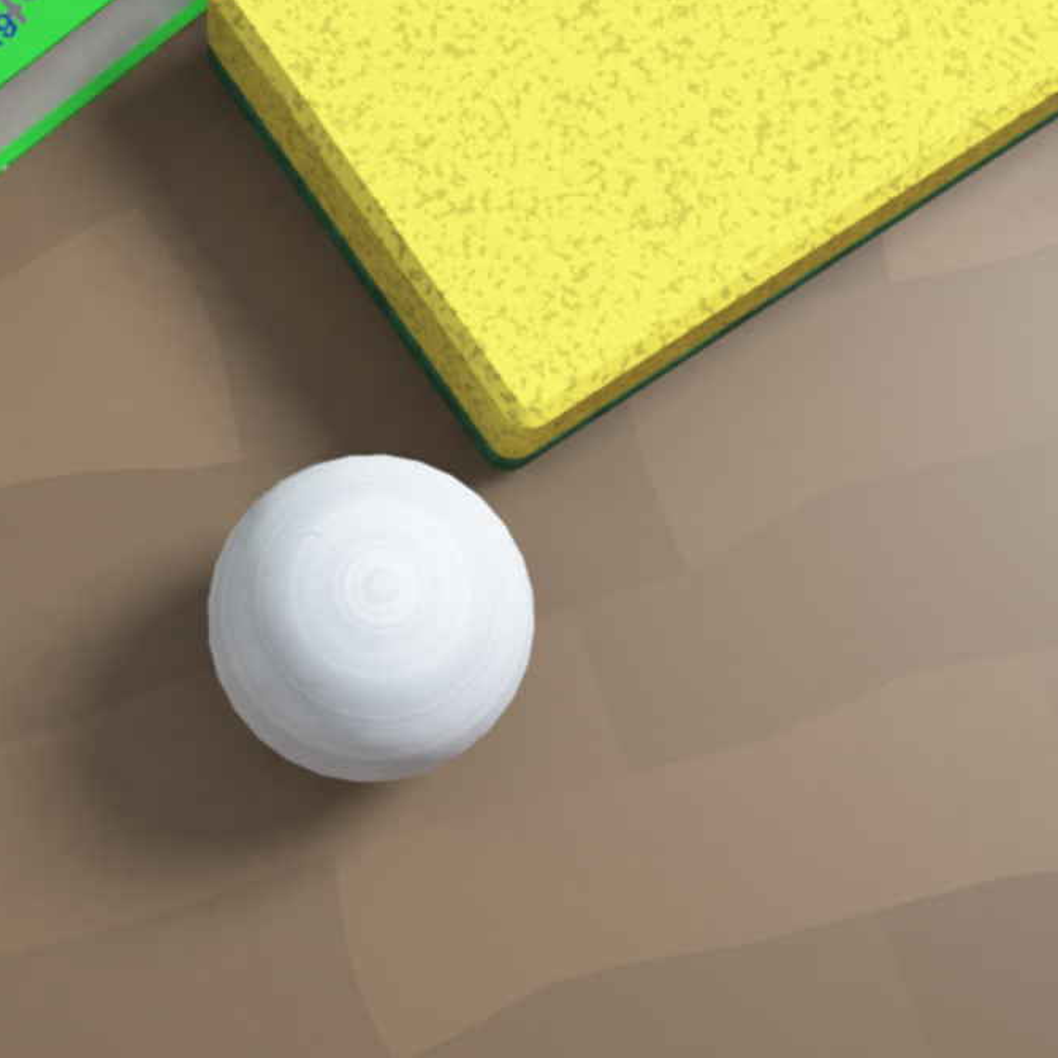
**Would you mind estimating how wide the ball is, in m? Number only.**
0.038

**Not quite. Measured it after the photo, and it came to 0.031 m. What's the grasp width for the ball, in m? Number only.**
0.031

